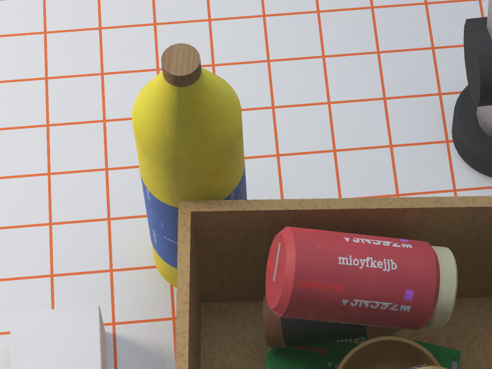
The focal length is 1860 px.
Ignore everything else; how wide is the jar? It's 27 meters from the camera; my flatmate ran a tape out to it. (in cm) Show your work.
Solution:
27 meters can't be right, so I'll go by the picture.
Depth ≈ 149.0 cm
Opposite edges: (357, 324), (365, 235)
Apparent span = sqrt((365 - 357)^2 + (324 - 235)^2) = 89 px
True span = depth * apparent span / focal length = 149.0 * 89 / 1860 = 7.1 cm
